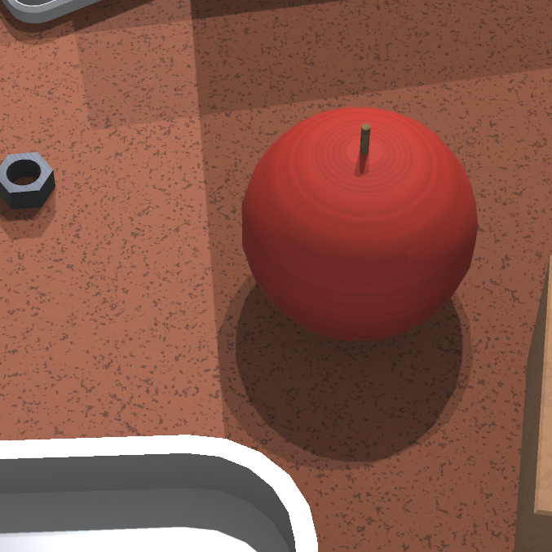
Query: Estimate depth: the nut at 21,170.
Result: Roughly 53.9 cm
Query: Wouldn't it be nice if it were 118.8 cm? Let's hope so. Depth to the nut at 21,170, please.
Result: Roughly 53.9 cm
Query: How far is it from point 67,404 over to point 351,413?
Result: Roughly 8.3 cm
